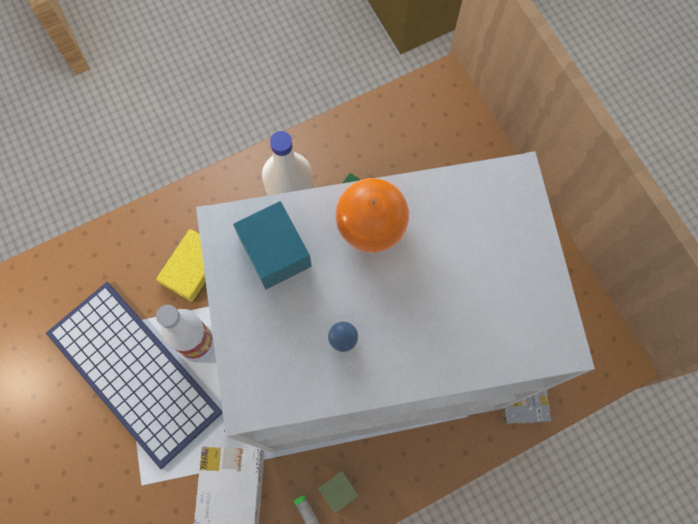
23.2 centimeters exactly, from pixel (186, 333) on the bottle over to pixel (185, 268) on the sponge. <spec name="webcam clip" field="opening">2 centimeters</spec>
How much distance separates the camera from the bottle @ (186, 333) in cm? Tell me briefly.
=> The bottle @ (186, 333) is at a depth of 128.2 centimeters.
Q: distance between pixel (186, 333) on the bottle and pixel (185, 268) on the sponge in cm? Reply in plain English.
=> Straight-line distance, pixel (186, 333) on the bottle to pixel (185, 268) on the sponge: 23.2 centimeters.
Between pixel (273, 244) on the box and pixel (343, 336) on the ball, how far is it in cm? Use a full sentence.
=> The direct distance between pixel (343, 336) on the ball and pixel (273, 244) on the box works out to 14 centimeters.
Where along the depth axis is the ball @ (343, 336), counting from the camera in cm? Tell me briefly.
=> The camera is separated from the ball @ (343, 336) by 87.7 centimeters.
